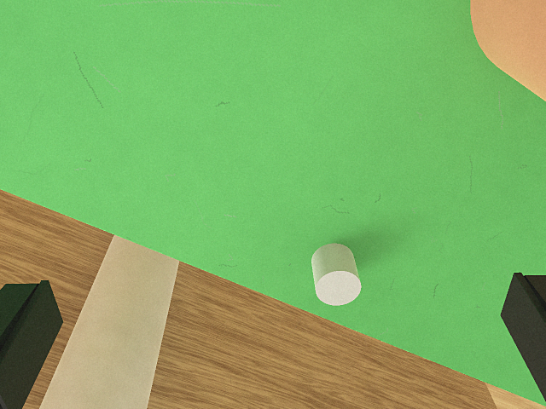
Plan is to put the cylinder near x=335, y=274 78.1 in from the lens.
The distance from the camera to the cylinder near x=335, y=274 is 9.6 in.
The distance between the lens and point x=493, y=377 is 12.7 in.
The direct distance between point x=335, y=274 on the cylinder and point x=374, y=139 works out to 2.7 in.
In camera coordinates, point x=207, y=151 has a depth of 9.2 in.
